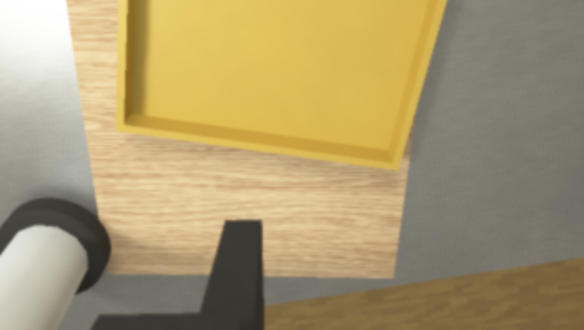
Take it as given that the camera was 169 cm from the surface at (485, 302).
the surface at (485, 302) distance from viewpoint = 169 cm.
